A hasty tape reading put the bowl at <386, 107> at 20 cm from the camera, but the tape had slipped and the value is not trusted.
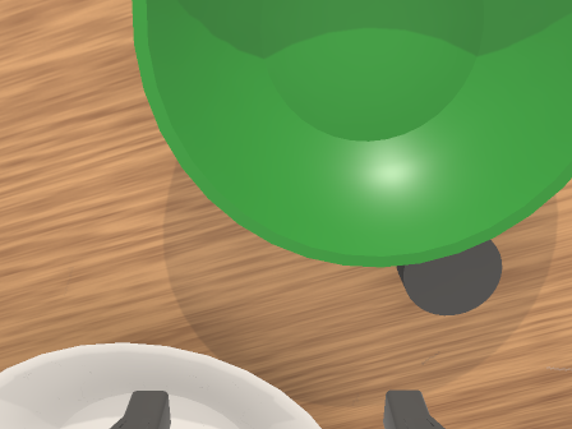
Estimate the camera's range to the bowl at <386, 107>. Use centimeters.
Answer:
I'd say 14.3 cm.
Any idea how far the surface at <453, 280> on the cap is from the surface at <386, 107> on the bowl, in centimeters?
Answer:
5.4 cm
